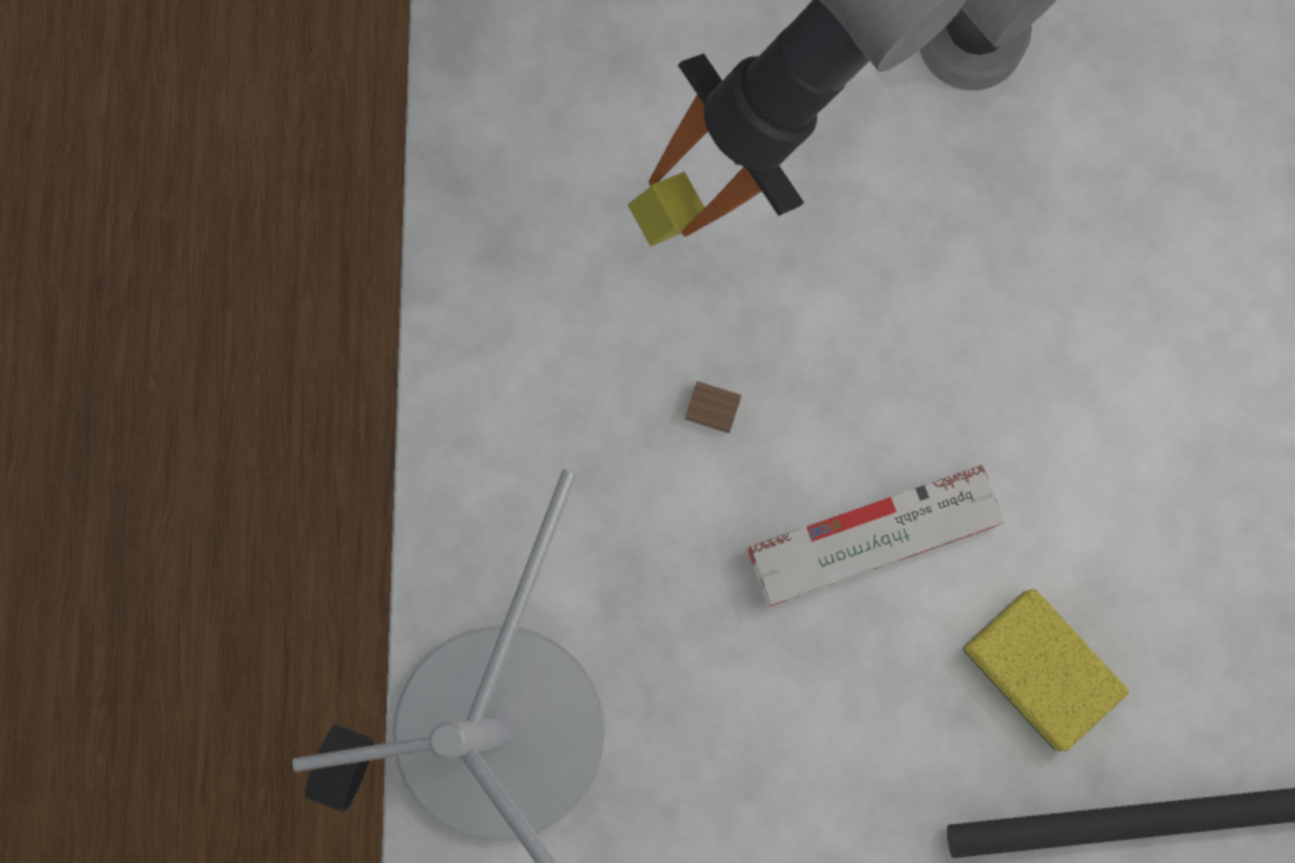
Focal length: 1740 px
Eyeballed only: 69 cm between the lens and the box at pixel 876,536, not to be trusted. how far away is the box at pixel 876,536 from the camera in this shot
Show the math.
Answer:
Real span ~ 4.5 cm
Edges: (865, 506), (885, 564)
Span in the image = sqrt((885 - 865)**2 + (564 - 506)**2) = 61 px
Depth = focal length * real span / span in the image = 1740 * 4.5 / 61 = 128.4 cm
